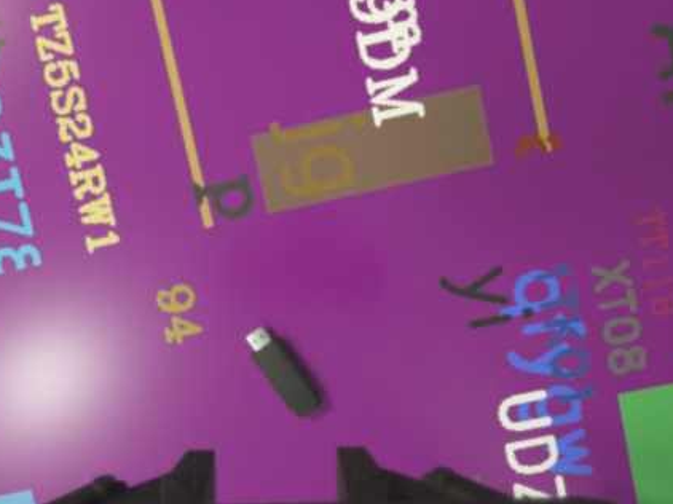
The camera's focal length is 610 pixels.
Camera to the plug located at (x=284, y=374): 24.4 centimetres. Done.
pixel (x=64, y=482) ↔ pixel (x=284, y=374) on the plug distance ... 10.6 centimetres
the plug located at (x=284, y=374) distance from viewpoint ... 24.4 centimetres
